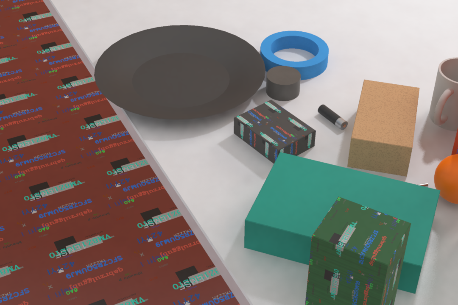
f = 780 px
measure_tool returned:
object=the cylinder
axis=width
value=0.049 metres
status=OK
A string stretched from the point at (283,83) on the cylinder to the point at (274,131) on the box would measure 0.114 metres.
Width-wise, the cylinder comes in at 0.049 metres.
